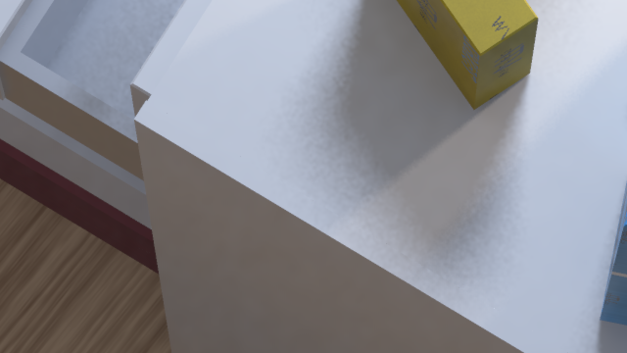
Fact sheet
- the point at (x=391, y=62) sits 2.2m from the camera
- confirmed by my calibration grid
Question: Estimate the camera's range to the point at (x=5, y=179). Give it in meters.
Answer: Roughly 2.62m.

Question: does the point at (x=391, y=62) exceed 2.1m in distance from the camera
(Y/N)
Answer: Y.

